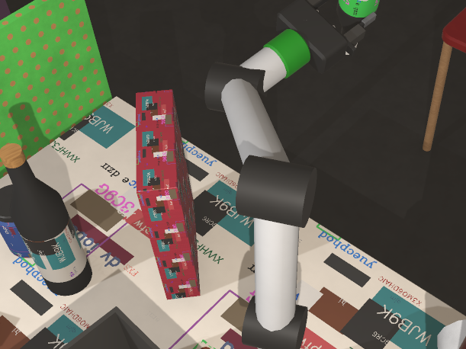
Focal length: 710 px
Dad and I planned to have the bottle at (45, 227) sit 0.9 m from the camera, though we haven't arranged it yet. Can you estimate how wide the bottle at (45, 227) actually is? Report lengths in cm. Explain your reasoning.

Distance from the camera ≈ 103.8 cm
Opposite edges: (18, 230), (65, 207)
Apparent size = √((65 − 18)² + (230 − 207)²) = 52 px
Real size = distance from the camera × apparent size ÷ focal length = 103.8 × 52 ÷ 710 = 7.6 cm
